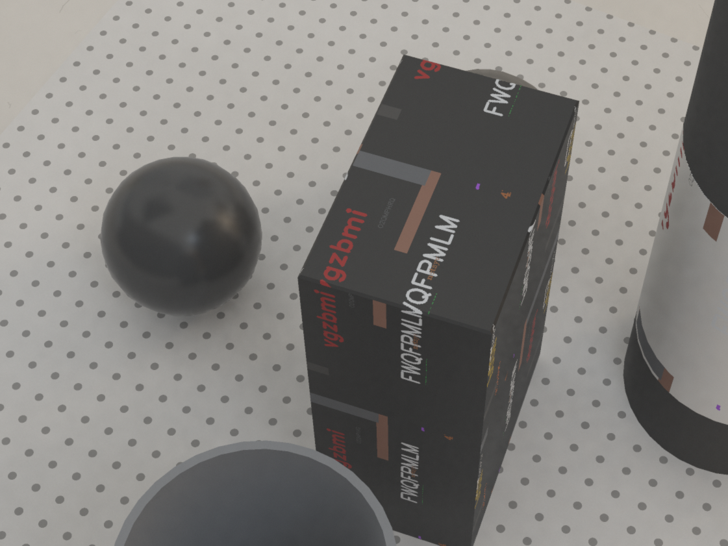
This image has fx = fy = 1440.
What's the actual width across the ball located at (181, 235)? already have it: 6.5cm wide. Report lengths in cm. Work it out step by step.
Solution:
Physical span = 6.5 cm (your figure)
There's nothing to calculate: the width is 6.5 cm.
